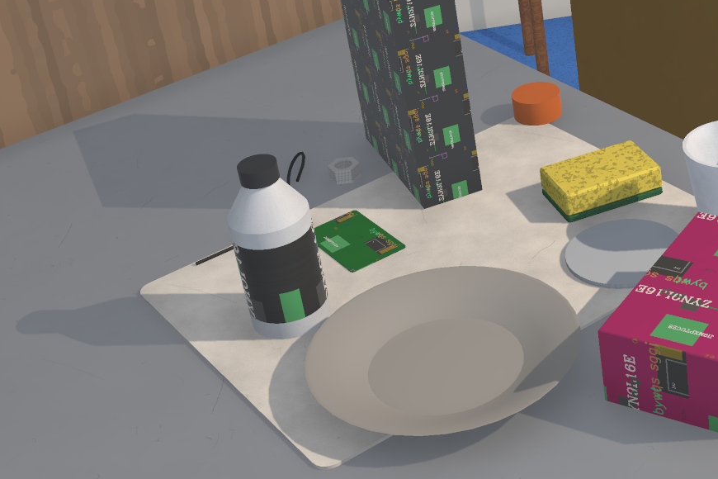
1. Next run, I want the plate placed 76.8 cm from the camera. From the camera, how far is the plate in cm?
106.2 cm
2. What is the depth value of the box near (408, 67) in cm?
119 cm
